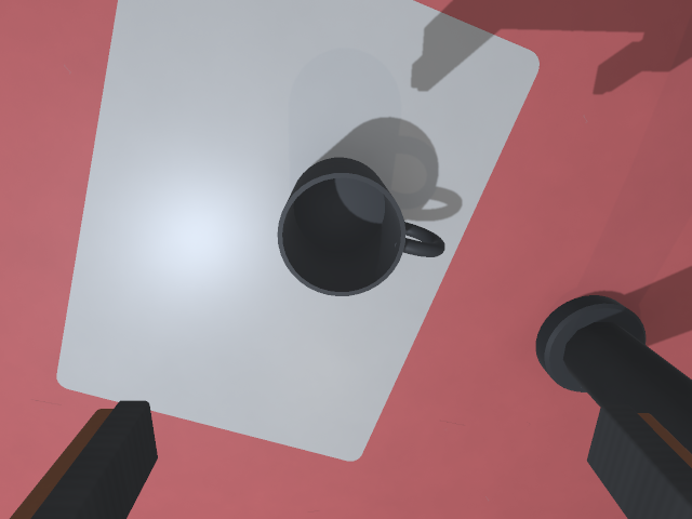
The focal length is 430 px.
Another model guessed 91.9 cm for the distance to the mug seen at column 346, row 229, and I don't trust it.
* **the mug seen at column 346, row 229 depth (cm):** 34.8
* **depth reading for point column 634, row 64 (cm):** 31.7
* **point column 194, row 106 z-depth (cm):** 31.7
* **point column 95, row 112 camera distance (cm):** 31.7
